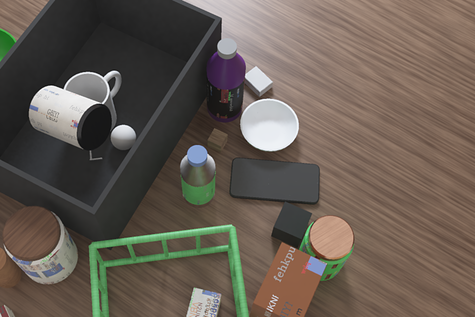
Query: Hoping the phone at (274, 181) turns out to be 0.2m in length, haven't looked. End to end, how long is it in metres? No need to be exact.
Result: 0.15
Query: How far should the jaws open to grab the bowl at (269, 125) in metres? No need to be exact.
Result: 0.1
